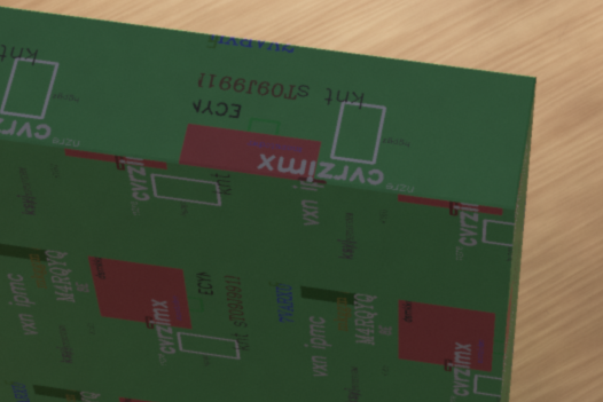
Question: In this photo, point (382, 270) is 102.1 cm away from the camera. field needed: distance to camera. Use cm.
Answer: 102.1 cm

